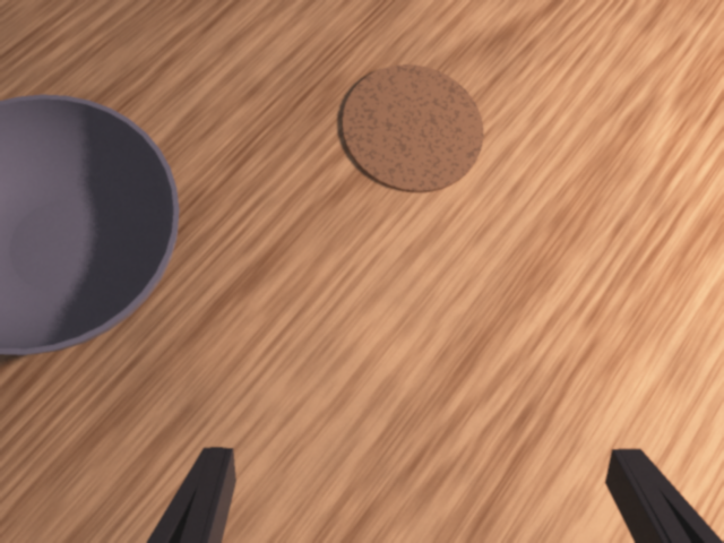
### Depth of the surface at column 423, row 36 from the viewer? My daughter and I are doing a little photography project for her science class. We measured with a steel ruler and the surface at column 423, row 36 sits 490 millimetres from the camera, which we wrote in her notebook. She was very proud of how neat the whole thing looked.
490 millimetres

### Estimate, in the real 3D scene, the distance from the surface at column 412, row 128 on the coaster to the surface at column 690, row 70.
approximately 235 millimetres

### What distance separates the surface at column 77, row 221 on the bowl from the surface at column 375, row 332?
approximately 202 millimetres

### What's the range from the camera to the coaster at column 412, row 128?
approximately 459 millimetres

